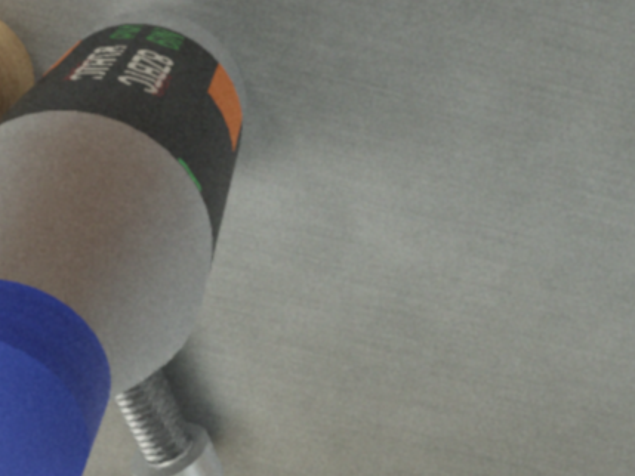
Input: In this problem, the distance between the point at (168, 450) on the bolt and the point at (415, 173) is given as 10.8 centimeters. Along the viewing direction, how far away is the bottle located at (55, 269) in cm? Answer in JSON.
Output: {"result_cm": 12.2}
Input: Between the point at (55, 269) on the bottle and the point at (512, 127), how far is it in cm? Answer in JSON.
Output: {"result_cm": 14.7}
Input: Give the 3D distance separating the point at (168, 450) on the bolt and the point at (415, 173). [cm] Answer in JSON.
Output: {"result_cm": 10.8}
